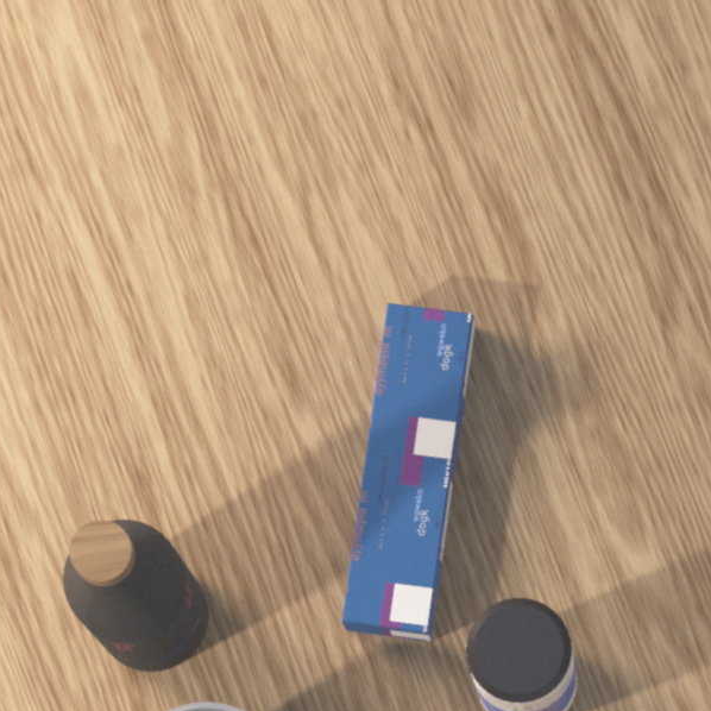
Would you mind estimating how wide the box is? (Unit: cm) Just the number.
5

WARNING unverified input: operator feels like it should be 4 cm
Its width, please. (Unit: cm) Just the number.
5

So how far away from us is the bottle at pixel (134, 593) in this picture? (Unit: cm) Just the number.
236

